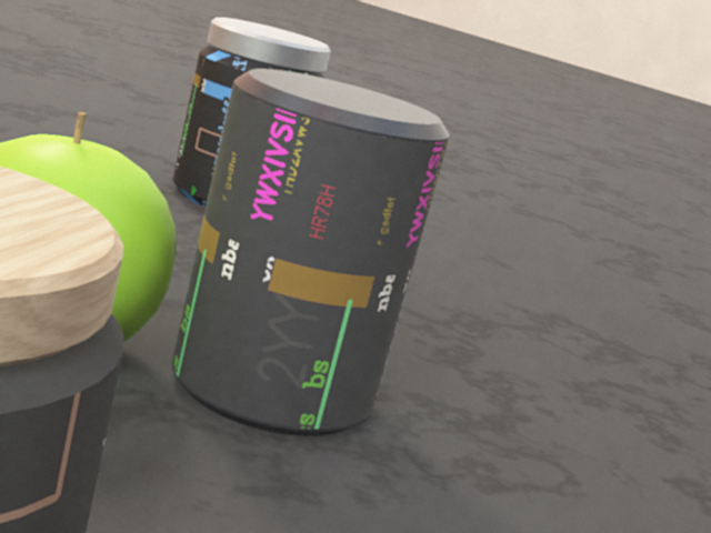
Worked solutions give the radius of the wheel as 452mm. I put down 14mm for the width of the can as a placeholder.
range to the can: 343mm.
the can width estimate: 71mm.
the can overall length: 122mm.
